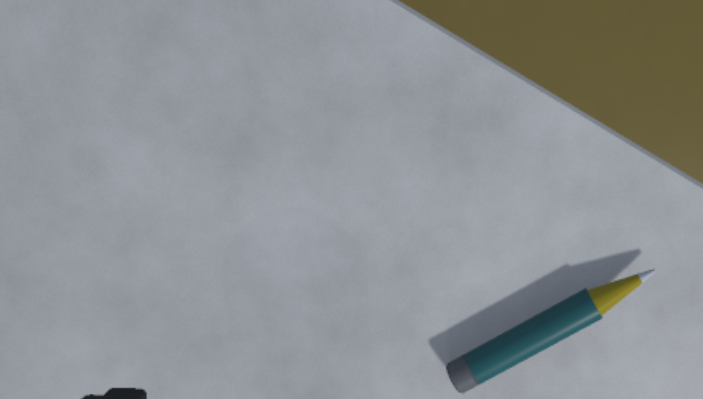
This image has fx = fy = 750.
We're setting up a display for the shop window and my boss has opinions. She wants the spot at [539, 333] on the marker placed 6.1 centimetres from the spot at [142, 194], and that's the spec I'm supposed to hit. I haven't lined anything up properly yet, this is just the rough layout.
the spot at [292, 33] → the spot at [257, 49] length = 1.8 centimetres
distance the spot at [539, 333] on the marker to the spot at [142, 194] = 20.3 centimetres
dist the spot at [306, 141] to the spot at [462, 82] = 7.9 centimetres
